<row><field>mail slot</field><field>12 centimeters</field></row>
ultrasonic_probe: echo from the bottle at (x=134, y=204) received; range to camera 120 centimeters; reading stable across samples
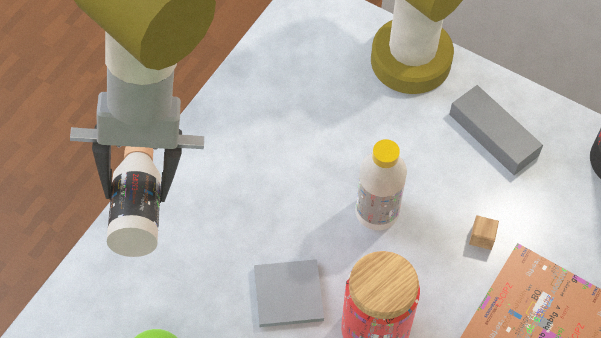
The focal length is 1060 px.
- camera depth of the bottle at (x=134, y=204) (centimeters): 120
